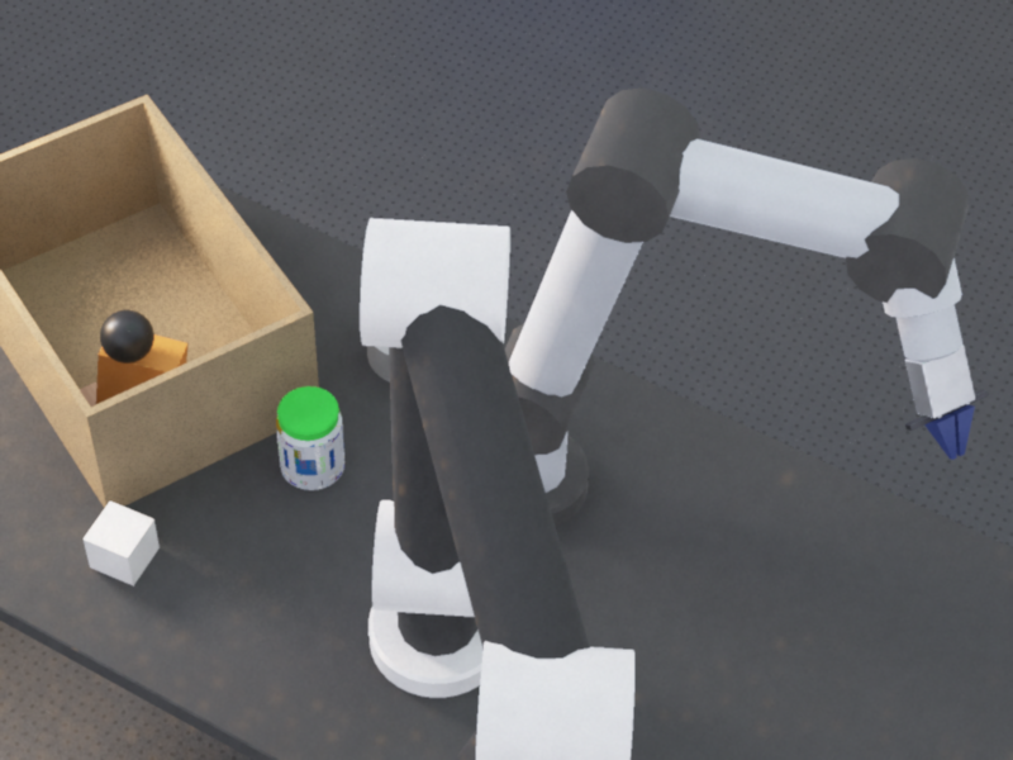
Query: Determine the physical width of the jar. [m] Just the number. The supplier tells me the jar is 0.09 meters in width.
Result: 0.09
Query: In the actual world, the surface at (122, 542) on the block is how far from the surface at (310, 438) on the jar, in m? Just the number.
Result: 0.3
